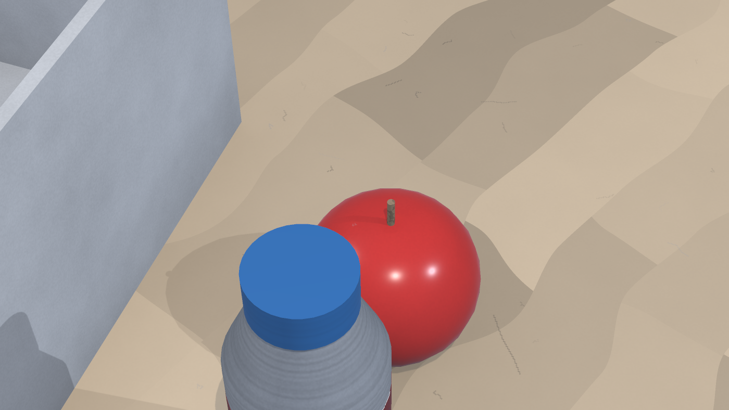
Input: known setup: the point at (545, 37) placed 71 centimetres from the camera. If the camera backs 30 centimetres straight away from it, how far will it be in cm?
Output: 101 centimetres
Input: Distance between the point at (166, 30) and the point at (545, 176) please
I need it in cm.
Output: 21.1 centimetres
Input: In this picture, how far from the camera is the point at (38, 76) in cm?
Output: 46 centimetres
